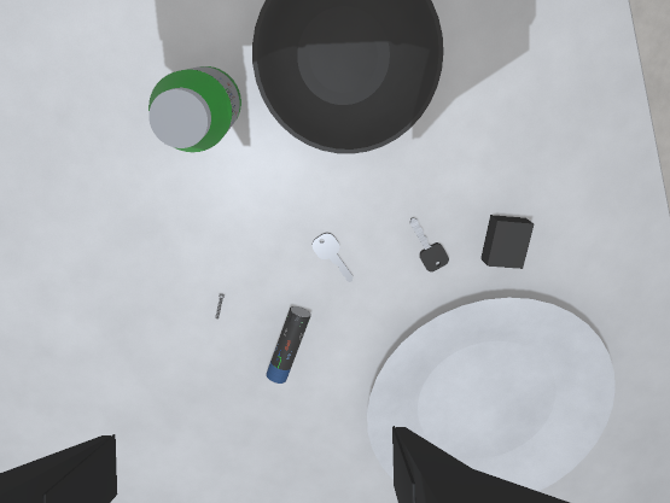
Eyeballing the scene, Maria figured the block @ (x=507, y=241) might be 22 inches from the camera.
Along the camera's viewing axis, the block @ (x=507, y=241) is 16.5 inches out.
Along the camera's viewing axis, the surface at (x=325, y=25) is 14.4 inches out.
